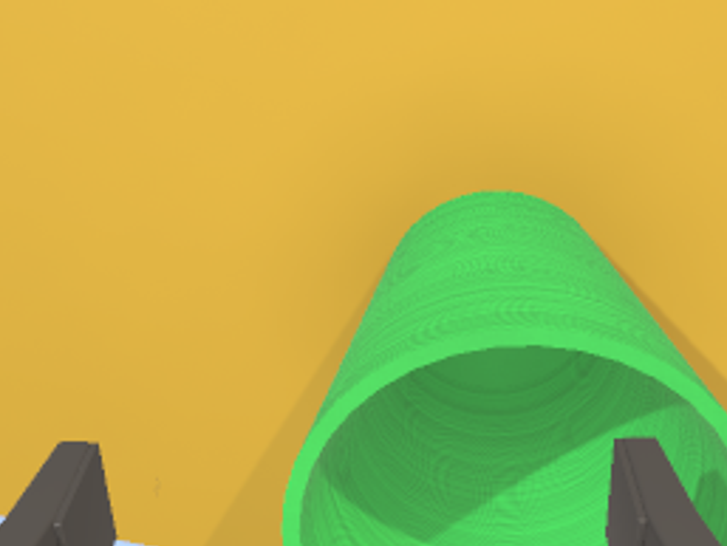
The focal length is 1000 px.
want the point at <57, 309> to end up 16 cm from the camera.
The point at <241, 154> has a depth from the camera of 25 cm.
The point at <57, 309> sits 27 cm from the camera.
